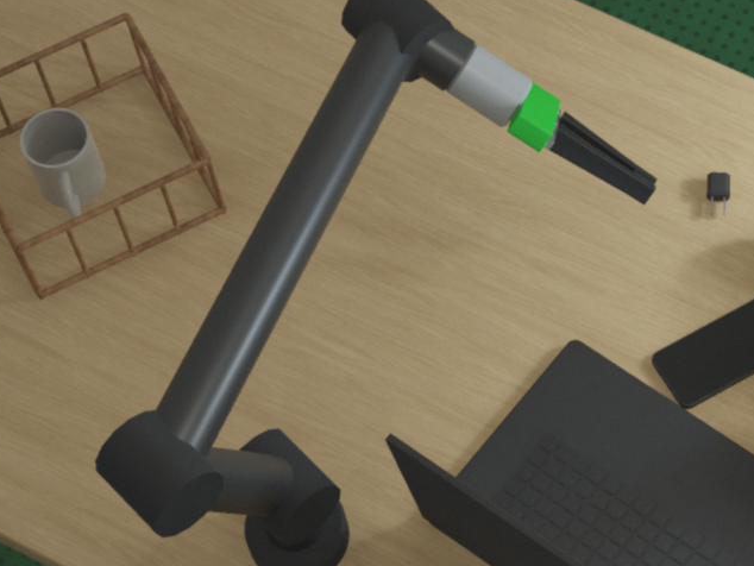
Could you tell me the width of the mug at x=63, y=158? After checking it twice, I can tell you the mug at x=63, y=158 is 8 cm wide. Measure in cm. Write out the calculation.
True size: about 8.0 cm (from the question)
So the width is 8.0 cm.
